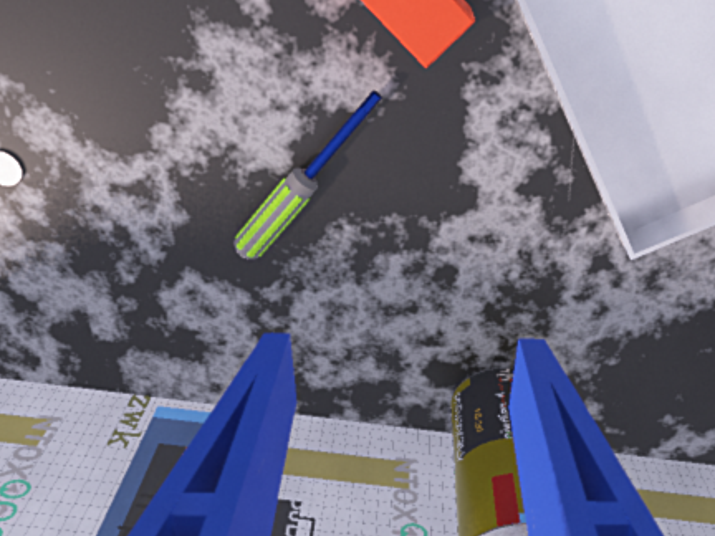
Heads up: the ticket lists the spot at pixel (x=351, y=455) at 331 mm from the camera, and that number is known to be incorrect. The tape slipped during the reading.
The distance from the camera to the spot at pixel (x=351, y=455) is 693 mm.
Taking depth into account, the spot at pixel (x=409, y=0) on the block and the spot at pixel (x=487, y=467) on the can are 242 mm apart.
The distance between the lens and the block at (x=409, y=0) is 263 mm.
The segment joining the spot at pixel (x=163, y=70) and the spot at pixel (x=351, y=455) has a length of 487 mm.
